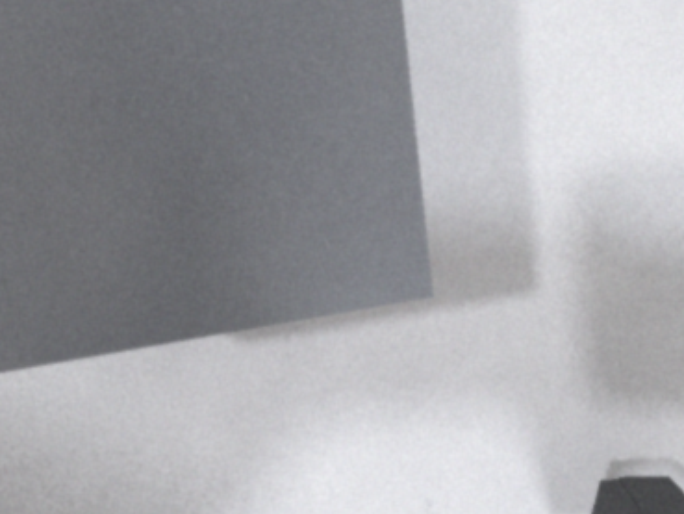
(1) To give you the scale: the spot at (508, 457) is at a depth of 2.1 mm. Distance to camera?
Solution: That 2.1 mm doesn't fit this picture. I'd estimate 106 mm.
